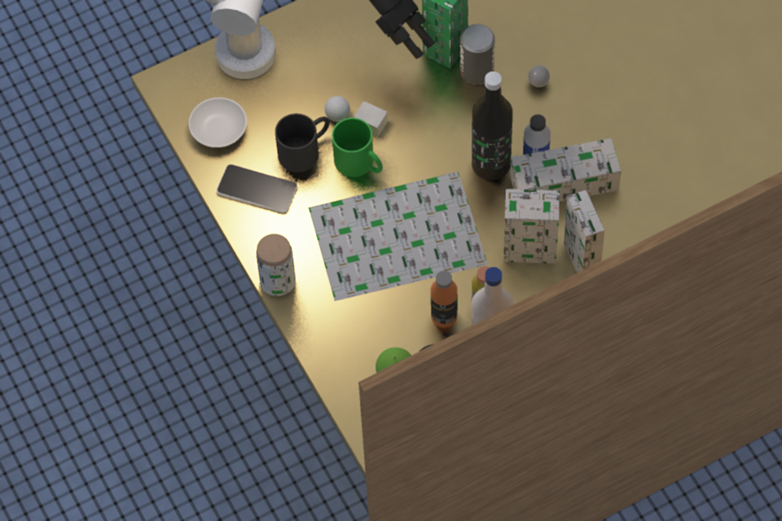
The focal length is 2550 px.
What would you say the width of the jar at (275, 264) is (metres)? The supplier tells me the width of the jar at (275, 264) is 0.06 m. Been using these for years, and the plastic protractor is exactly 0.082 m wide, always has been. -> 0.06
